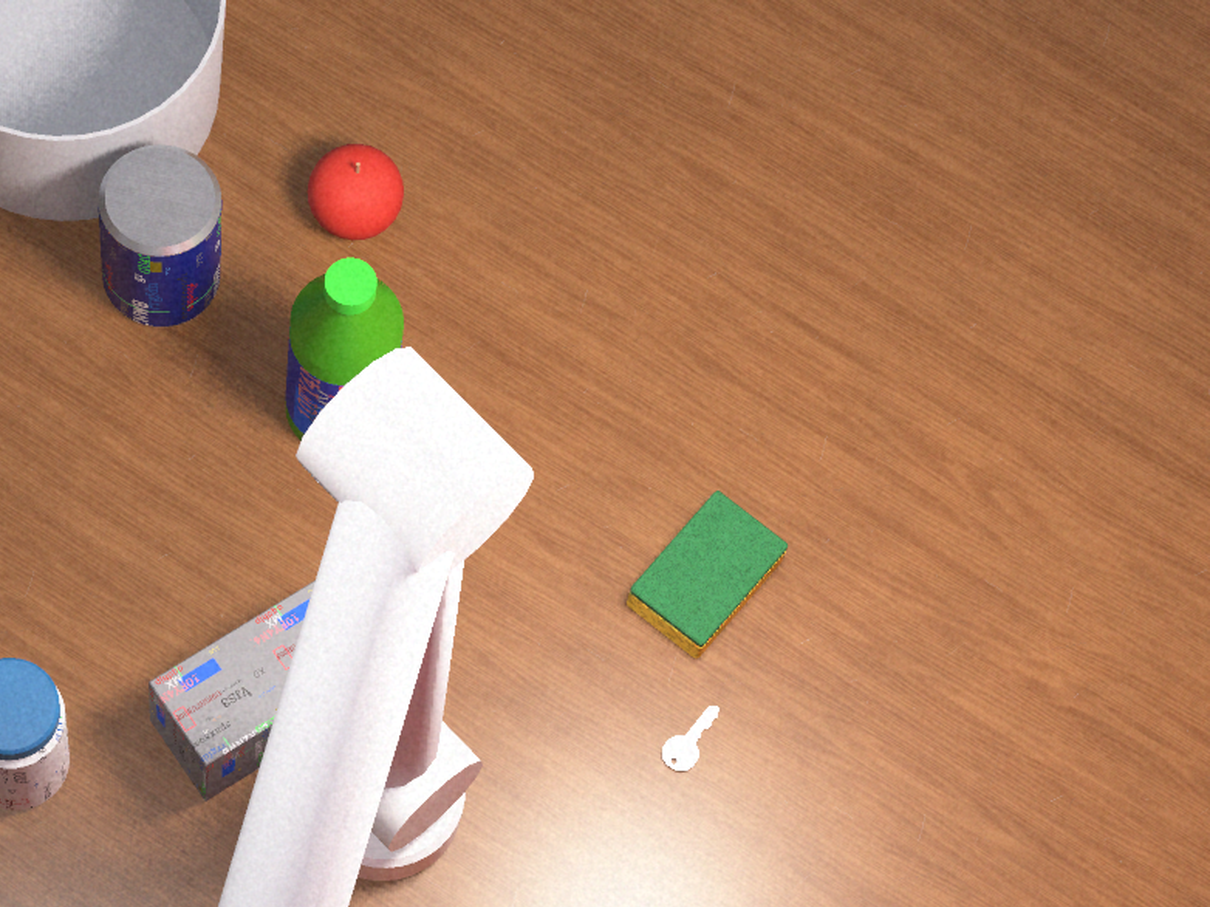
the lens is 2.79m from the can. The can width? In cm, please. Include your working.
Depth ≈ 279.0 cm, as given
Endpoints: (101, 236), (220, 236)
Size in the image = 220 - 101 = 119 px
Focal length ≈ 3760 px
Physical size = depth · size in the image / focal length = 279.0 · 119 / 3760 = 8.8 cm
